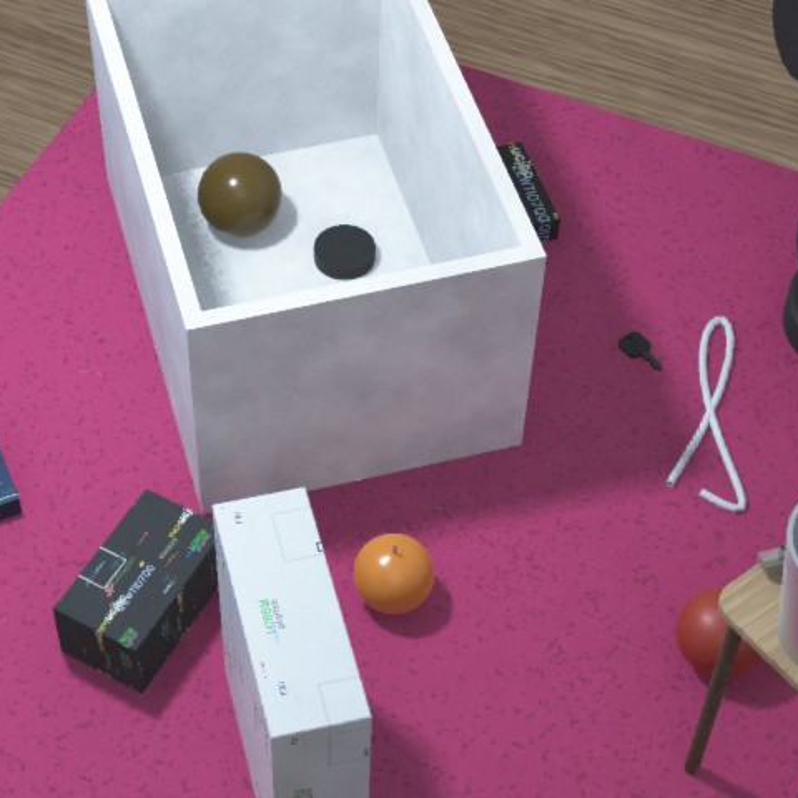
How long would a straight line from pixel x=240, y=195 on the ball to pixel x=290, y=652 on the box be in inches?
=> 21.7
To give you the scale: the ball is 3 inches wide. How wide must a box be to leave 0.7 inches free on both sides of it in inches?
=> 4.4
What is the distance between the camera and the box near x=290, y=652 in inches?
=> 49.9
